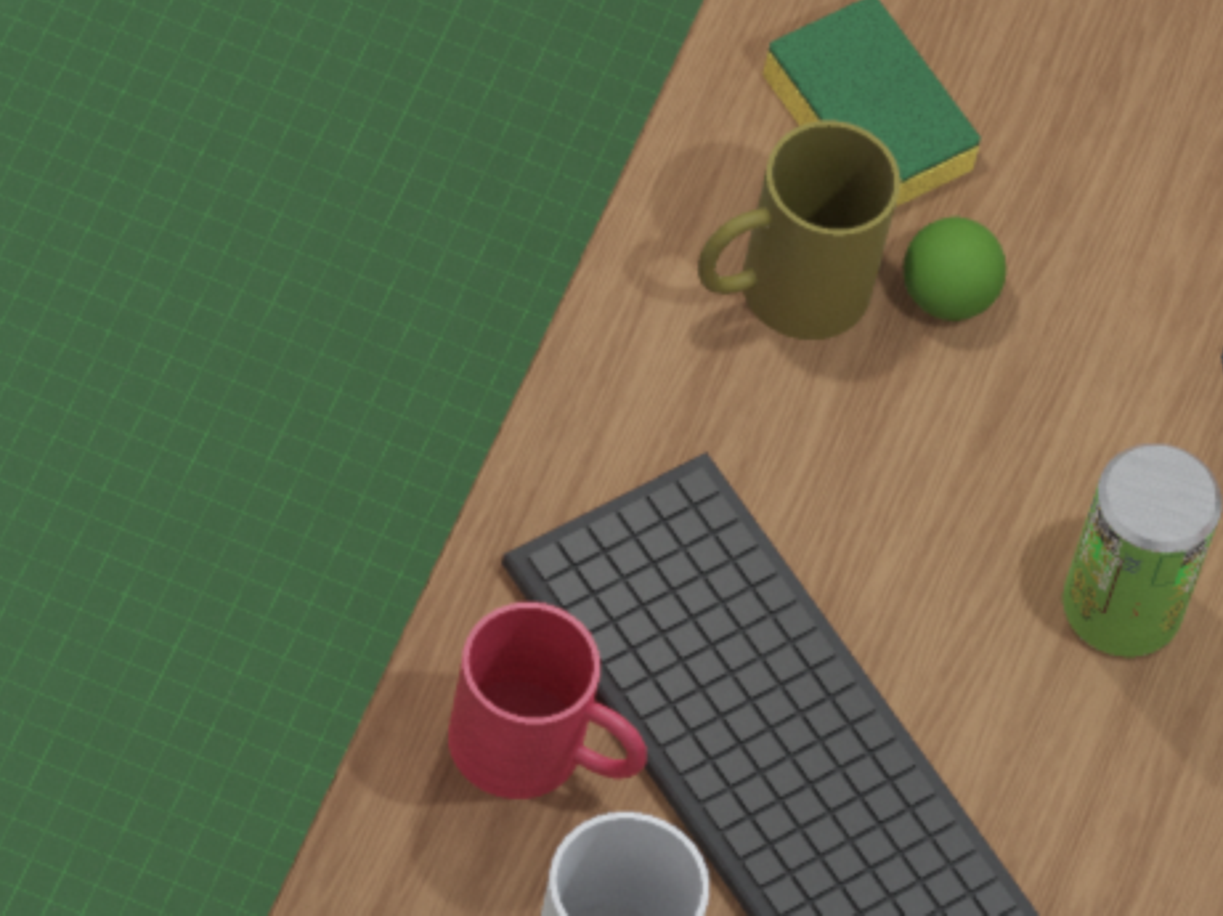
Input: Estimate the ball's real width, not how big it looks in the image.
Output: 0.05 m
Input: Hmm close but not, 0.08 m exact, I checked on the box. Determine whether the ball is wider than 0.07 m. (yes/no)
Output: yes
